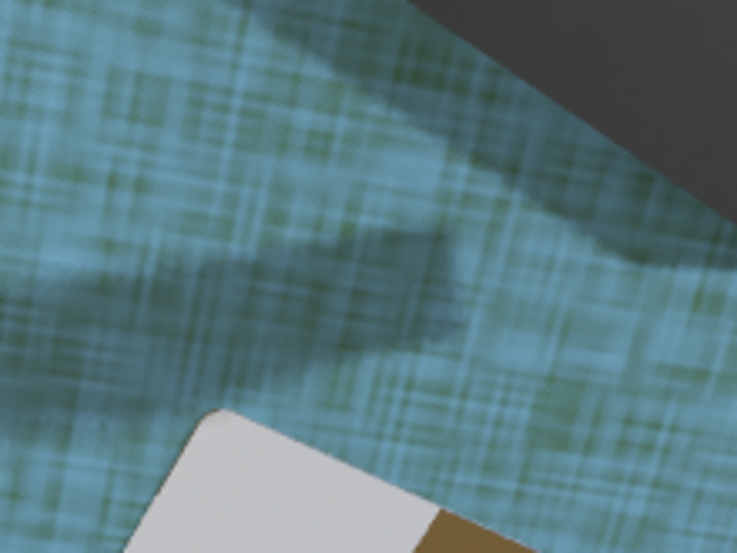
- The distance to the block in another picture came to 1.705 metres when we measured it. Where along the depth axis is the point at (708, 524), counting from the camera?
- 0.209 metres.
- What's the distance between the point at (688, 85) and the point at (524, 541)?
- 0.09 metres.
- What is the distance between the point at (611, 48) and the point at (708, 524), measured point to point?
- 0.097 metres.
